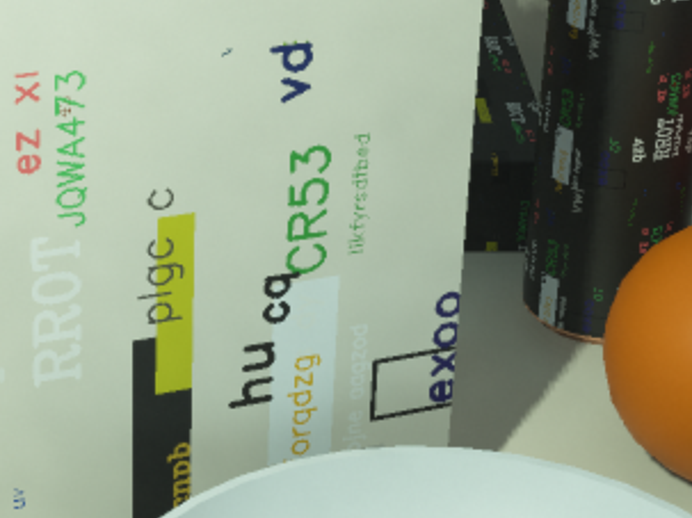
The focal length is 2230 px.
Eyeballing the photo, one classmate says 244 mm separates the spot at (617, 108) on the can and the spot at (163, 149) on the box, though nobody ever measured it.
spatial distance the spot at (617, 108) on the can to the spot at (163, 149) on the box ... 192 mm
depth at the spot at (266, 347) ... 588 mm
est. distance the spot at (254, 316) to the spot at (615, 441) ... 153 mm
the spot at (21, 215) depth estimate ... 541 mm
